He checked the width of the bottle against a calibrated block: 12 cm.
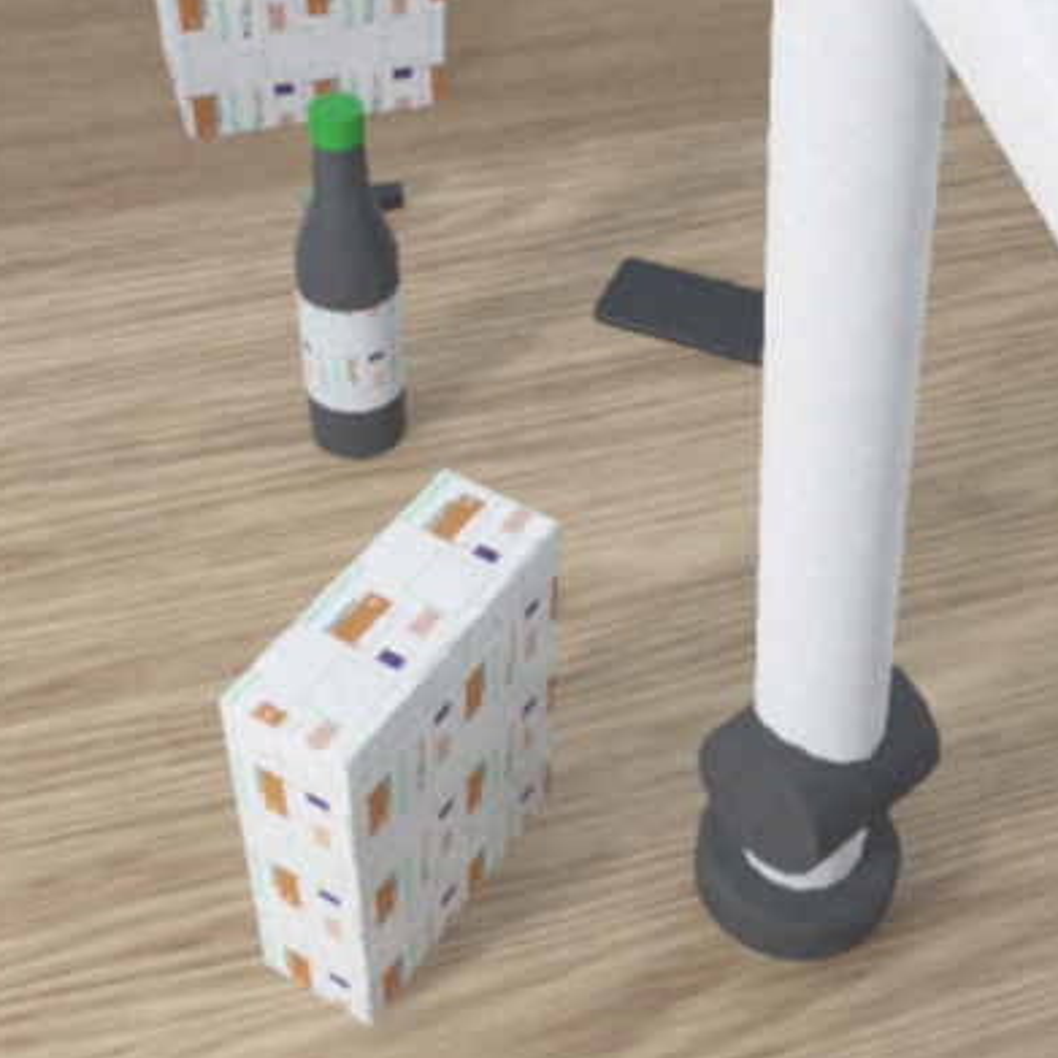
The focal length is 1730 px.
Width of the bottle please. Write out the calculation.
Actual size = 12.0 cm (as stated)
So the width is 12.0 cm.
